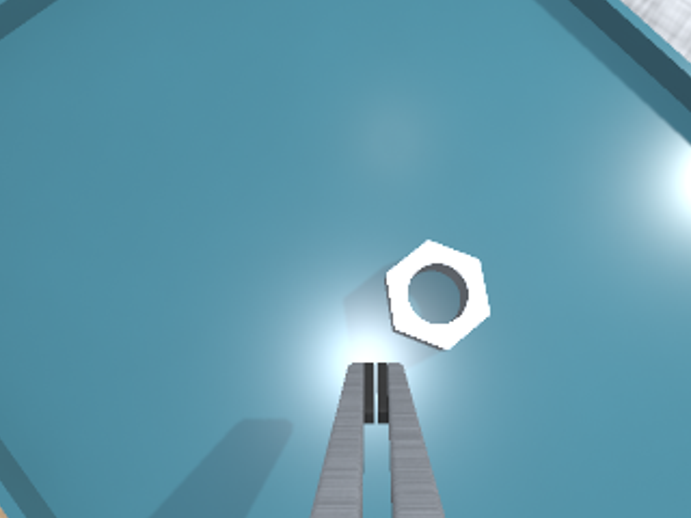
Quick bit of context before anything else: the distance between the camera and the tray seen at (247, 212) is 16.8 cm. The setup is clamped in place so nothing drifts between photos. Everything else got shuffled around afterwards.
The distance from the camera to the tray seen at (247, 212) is 16.8 cm.
